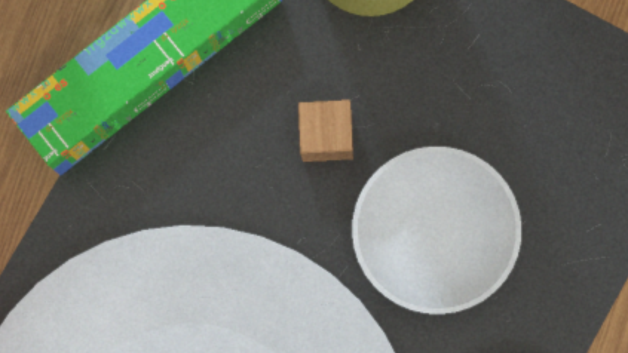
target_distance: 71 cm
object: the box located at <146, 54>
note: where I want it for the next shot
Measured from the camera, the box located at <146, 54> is 92 cm away.
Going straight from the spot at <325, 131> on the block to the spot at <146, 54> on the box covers 11.5 cm.
